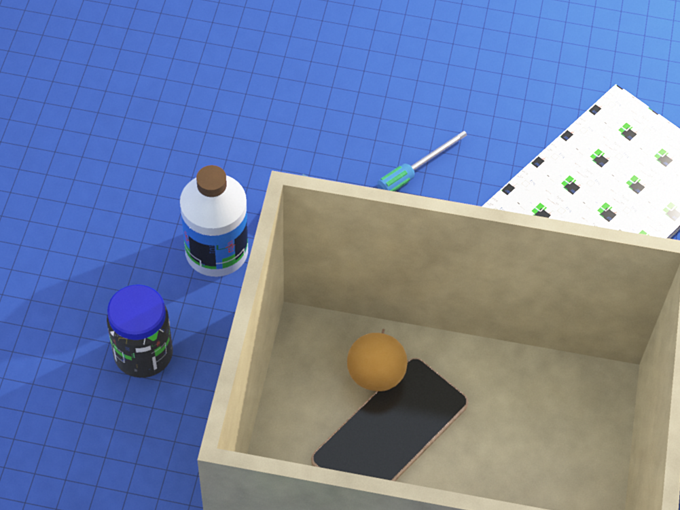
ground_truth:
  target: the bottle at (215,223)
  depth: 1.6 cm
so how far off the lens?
It looks closer to 1.6 meters, so I'd double-check that 1.6 cm.
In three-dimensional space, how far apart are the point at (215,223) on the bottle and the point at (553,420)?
0.39 meters.
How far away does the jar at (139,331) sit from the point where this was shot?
1.53 meters.
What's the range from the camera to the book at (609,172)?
1.74 meters.
